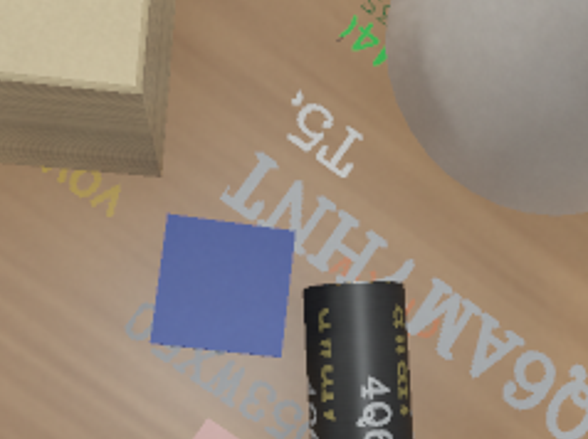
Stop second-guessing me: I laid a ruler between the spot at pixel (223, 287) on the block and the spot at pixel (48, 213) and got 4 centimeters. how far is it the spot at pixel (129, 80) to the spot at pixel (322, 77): About 6 centimeters
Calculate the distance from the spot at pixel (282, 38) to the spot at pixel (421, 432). About 8 centimeters
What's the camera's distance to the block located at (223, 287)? About 12 centimeters
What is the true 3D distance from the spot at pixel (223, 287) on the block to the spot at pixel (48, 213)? 4 centimeters
